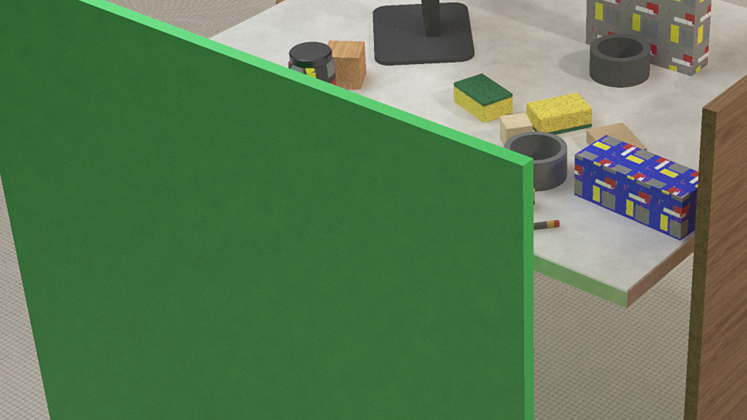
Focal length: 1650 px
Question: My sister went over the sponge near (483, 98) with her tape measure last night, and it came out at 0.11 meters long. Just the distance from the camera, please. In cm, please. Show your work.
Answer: Actual size = 11.0 cm (given)
Edges: (457, 81), (508, 114)
Size in pixels = sqrt((508 - 457)^2 + (114 - 81)^2) = 61 px
Distance = focal length * actual size / size in pixels = 1650 * 11.0 / 61 = 297.5 cm
